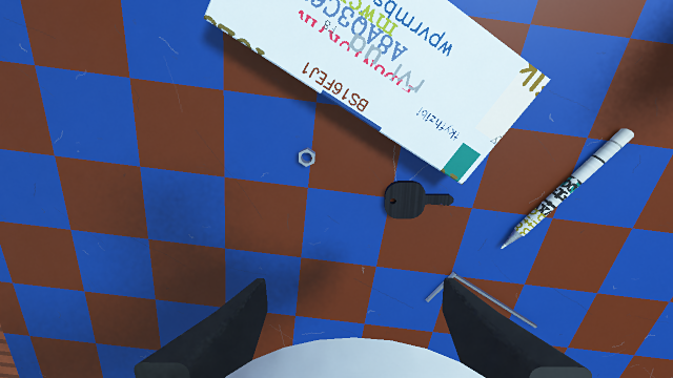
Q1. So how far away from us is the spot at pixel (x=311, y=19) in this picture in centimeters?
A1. 14.7 cm

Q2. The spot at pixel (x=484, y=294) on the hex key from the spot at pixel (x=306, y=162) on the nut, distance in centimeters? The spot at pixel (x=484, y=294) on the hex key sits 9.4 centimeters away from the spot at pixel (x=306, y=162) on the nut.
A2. 9.4 cm

